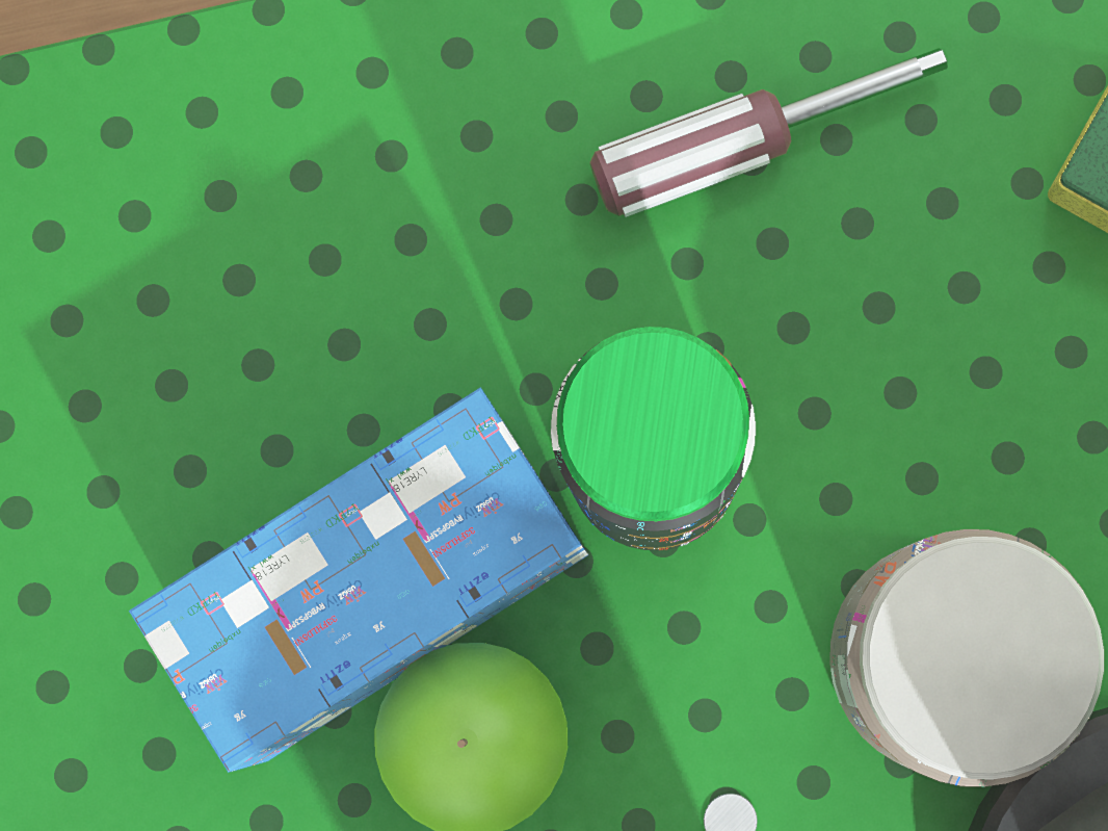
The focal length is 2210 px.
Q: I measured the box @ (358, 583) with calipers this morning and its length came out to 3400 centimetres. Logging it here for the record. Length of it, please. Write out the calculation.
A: 3400 centimetres can't be right, so I'll go by the picture.
Distance from the camera: about 71.1 cm
Opposite edges: (182, 696), (534, 471)
Size in pixels = sqrt((534 - 182)^2 + (696 - 471)^2) = 418 px
Actual size = distance from the camera * size in pixels / focal length = 71.1 * 418 / 2210 = 13.4 cm
